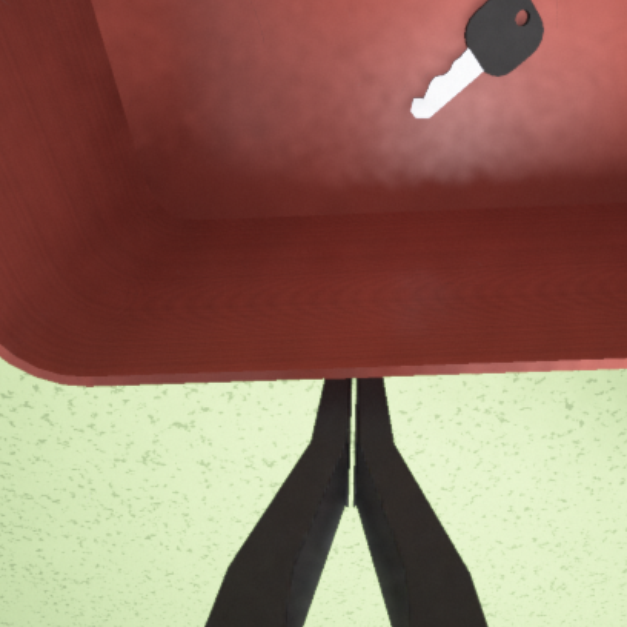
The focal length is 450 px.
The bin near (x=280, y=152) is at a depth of 149 millimetres.
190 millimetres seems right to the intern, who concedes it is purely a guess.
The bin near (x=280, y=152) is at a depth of 149 millimetres.
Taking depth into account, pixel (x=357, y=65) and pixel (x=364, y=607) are 355 millimetres apart.
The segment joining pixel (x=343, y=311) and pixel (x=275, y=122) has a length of 72 millimetres.
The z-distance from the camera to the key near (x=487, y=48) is 123 millimetres.
